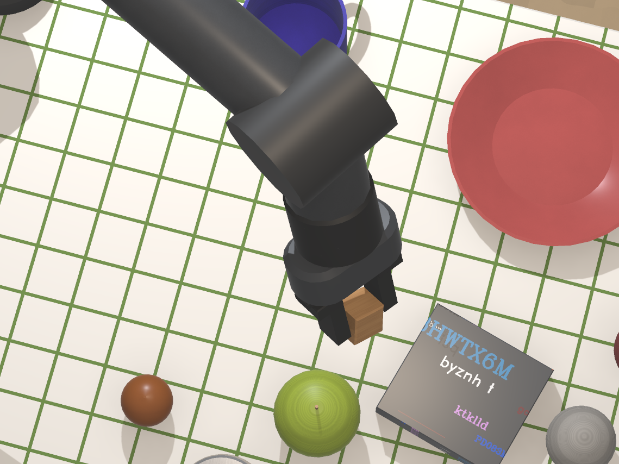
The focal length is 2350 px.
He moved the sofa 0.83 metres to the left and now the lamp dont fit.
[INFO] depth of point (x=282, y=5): 2.01 metres
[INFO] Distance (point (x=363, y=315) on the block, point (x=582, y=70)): 0.33 metres
